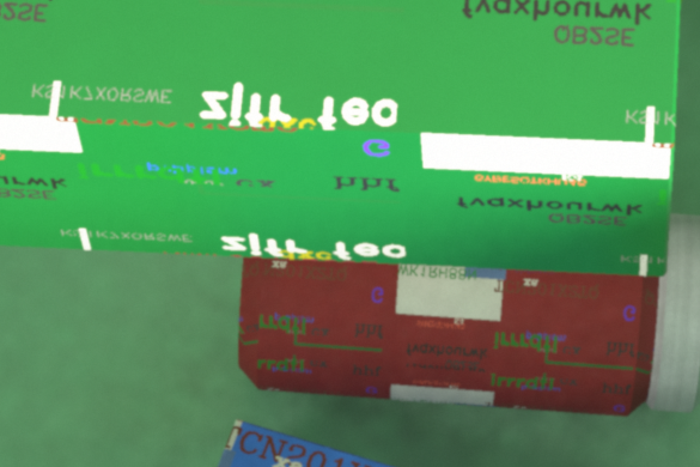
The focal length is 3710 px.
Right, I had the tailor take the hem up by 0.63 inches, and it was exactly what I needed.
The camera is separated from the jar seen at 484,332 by 41.1 inches.
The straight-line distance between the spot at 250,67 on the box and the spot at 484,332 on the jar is 6.9 inches.
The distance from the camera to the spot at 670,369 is 41.3 inches.
